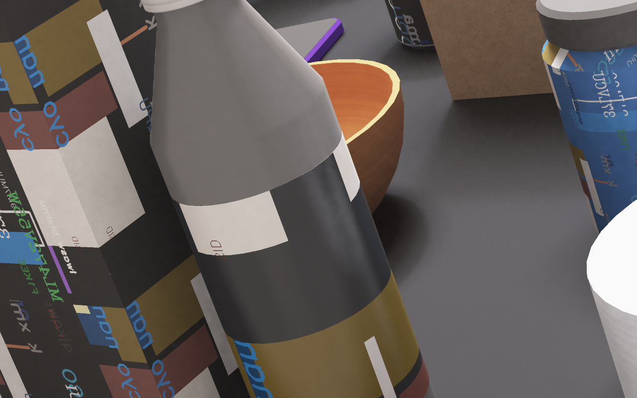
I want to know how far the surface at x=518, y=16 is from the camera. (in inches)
Close to 33.1 inches.
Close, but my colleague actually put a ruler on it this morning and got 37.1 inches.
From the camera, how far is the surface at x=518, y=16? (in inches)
It's 37.1 inches, as stated.
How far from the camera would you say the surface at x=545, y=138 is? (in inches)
Depth: 35.6 inches.
